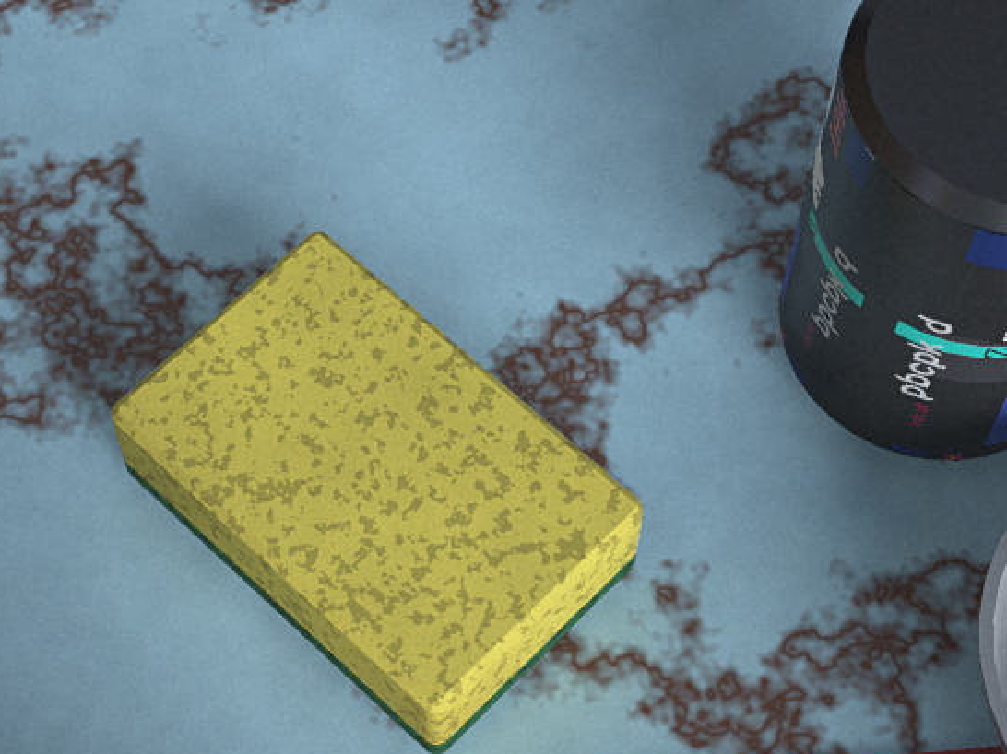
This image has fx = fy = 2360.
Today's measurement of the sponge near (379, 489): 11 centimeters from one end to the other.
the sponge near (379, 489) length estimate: 11 centimeters
